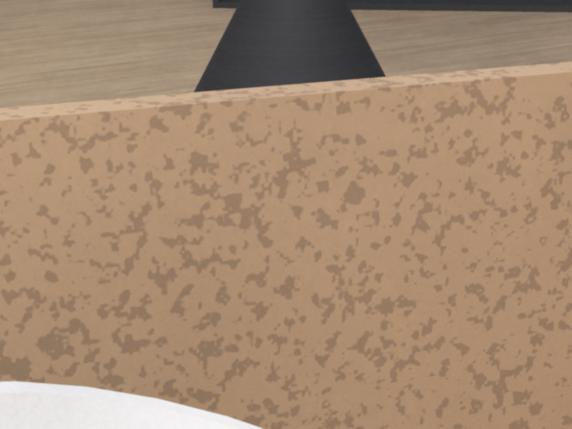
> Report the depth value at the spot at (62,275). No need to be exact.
~22 centimeters
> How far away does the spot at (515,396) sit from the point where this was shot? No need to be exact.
~27 centimeters
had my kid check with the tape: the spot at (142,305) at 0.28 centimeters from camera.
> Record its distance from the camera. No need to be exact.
Roughly 23 centimeters. The 0.28 centimeters figure must have the wrong number or unit.
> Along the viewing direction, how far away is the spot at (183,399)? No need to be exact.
~24 centimeters
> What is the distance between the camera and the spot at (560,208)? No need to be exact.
~26 centimeters
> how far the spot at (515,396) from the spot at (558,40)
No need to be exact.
~118 centimeters
